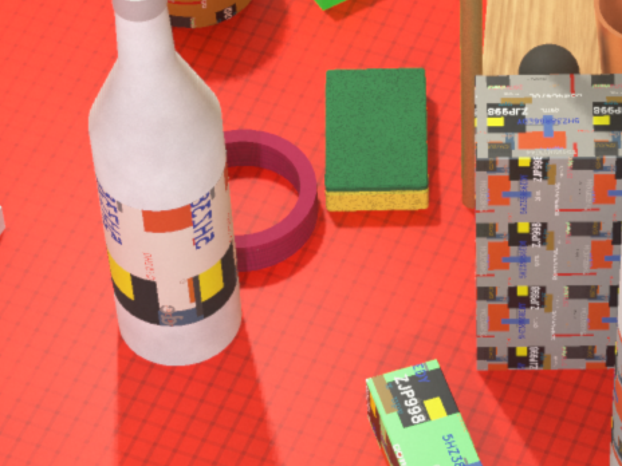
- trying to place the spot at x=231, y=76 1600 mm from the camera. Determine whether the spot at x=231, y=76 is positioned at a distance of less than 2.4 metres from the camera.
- yes
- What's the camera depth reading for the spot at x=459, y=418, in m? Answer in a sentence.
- Along the camera's viewing axis, the spot at x=459, y=418 is 1.81 metres out.
